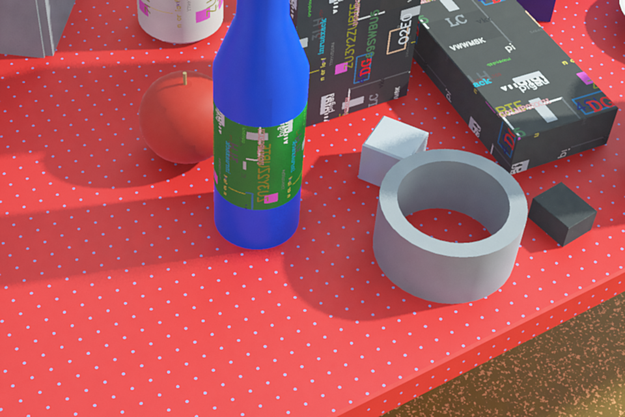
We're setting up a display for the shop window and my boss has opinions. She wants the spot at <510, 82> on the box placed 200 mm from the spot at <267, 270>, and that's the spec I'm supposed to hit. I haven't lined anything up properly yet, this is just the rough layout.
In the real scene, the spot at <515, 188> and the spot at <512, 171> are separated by 76 mm, point to point.
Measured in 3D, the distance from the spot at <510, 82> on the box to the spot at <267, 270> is 244 mm.
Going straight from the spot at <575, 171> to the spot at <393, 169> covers 162 mm.
